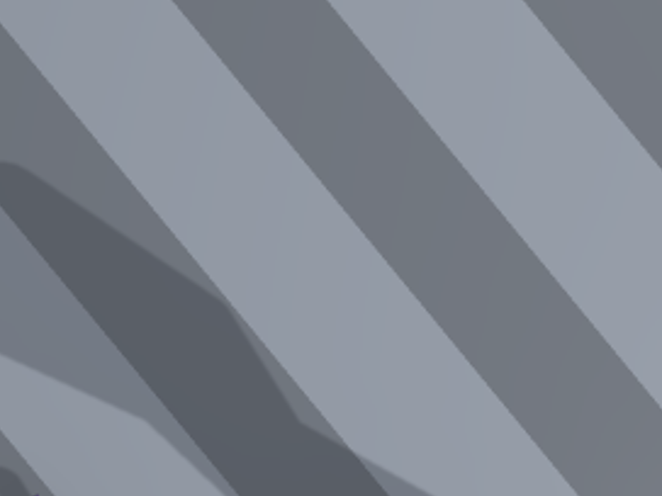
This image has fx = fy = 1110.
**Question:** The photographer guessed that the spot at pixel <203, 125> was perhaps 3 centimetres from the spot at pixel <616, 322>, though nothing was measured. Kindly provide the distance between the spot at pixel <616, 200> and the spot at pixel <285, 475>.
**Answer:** 5.2 centimetres.

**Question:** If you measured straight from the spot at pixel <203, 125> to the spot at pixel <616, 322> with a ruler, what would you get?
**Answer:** 5.6 centimetres.

